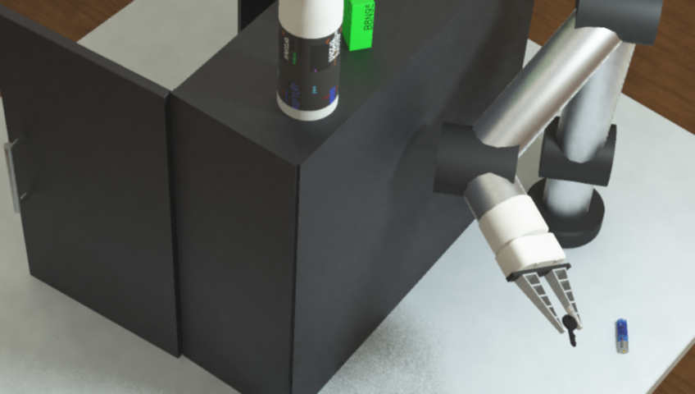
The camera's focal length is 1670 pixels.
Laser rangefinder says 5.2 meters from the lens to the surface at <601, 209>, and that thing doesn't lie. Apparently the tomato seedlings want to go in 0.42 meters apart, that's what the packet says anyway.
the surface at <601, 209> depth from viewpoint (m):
5.2
